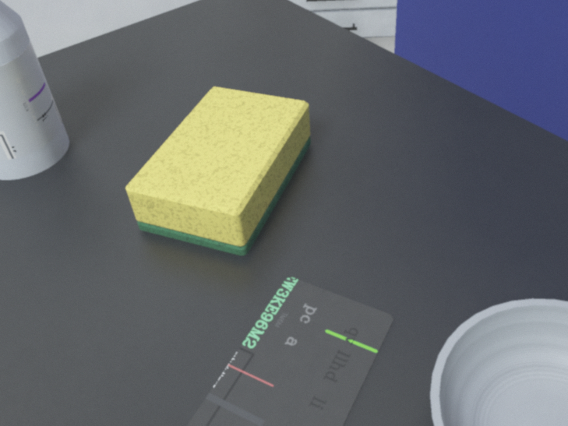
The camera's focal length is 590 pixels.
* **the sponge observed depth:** 29.8cm
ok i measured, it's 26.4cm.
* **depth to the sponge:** 26.4cm
